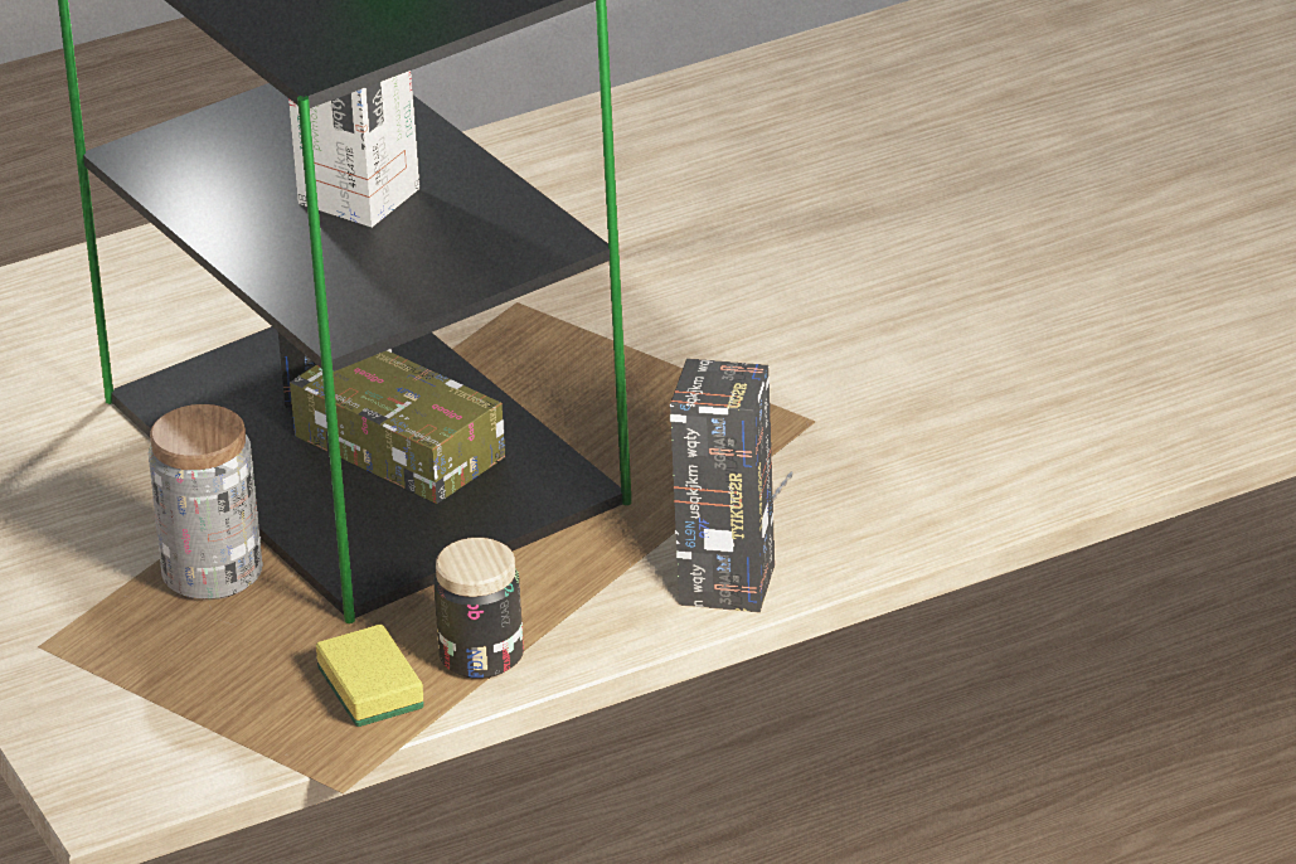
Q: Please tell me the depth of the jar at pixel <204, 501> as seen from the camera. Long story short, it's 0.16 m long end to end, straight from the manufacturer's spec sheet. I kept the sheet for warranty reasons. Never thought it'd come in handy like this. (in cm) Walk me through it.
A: Real size ≈ 16.0 cm (given)
Opposite edges: (194, 404), (215, 598)
Size in the image = √((215 - 194)² + (598 - 404)²) = 195 px
Focal length ≈ 5160 px
Distance = focal length × real size / size in the image = 5160 × 16.0 / 195 = 423.4 cm
